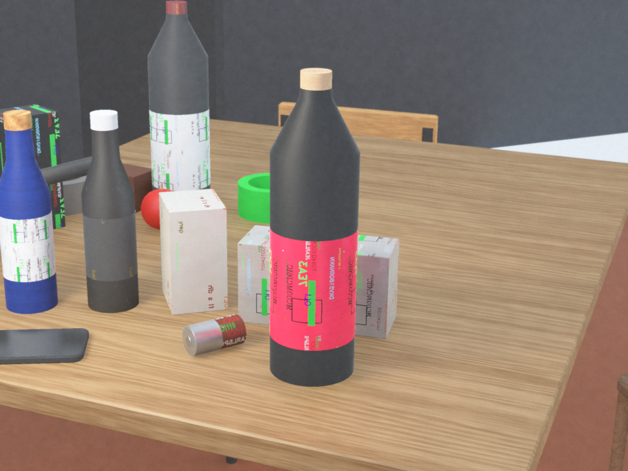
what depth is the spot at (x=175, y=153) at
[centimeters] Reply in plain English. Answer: About 152.9 centimetres from the camera.
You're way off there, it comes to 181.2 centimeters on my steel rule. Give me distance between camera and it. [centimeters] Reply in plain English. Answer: Depth: 181.2 centimetres.
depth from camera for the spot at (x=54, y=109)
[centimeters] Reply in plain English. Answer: Depth: 550.1 centimetres.
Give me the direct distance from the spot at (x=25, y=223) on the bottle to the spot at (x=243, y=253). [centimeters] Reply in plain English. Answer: I get 29.4 centimetres.
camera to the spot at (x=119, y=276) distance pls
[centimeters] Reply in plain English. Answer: 142.8 centimetres.
